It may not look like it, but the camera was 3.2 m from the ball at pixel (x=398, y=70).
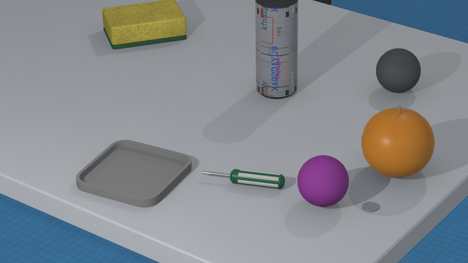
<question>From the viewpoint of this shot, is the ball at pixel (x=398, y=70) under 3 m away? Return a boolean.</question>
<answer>False</answer>
